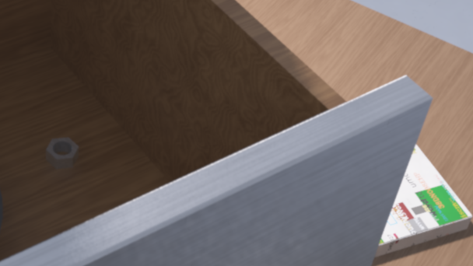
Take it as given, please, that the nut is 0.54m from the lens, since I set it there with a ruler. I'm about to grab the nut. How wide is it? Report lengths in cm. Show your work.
Depth ≈ 54.0 cm (given)
Edge pixels: (46, 153), (78, 153)
Span in pixels = 78 - 46 = 32 px
Focal length ≈ 1030 px
Real span = depth · span in pixels / focal length = 54.0 · 32 / 1030 = 1.7 cm
